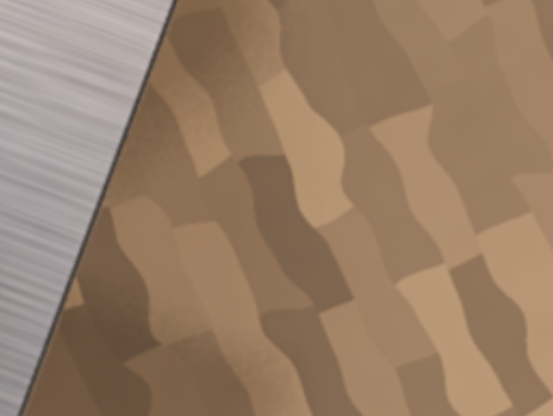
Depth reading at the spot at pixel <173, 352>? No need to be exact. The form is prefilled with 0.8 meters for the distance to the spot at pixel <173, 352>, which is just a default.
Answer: around 0.9 meters
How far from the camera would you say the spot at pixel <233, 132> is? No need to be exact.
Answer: around 0.9 meters
